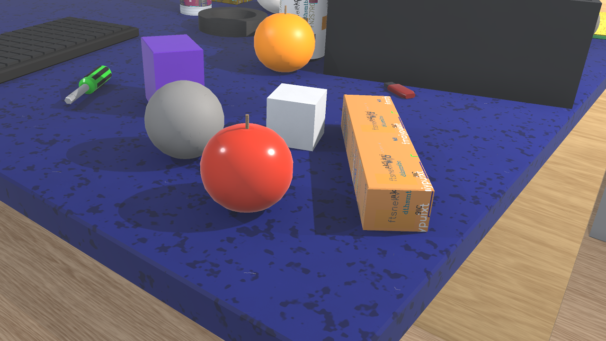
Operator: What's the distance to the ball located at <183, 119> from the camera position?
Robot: 44.6 centimeters
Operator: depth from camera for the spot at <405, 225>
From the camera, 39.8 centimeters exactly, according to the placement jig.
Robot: 39.8 centimeters
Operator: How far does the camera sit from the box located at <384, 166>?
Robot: 41.4 centimeters
